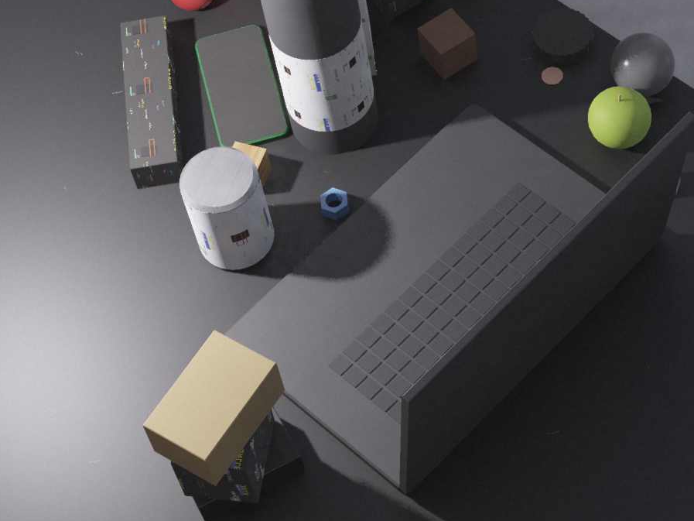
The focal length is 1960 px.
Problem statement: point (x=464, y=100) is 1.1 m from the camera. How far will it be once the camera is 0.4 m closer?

It works out to 0.7 m.

